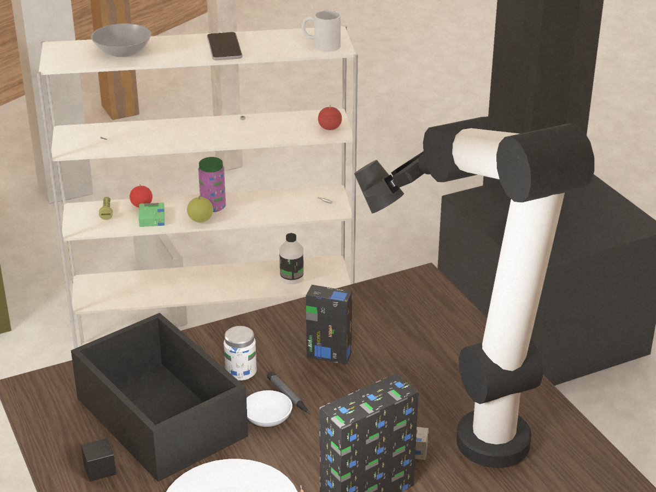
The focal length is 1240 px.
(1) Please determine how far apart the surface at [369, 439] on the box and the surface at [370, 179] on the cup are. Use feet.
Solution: About 2 ft.
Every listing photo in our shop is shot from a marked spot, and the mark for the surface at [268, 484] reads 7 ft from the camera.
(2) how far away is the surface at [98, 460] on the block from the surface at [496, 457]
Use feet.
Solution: About 2 ft.
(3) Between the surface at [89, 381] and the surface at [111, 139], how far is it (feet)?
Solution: About 4 ft.
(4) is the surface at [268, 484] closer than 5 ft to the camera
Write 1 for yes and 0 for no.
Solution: 0
